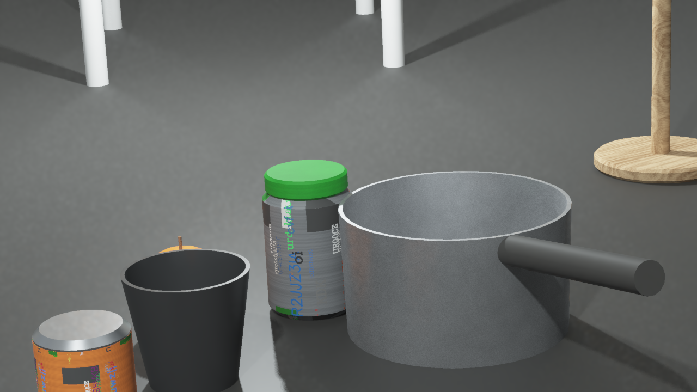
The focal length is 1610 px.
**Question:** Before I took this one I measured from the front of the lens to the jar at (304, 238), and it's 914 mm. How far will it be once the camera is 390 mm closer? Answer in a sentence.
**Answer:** It works out to 524 mm.

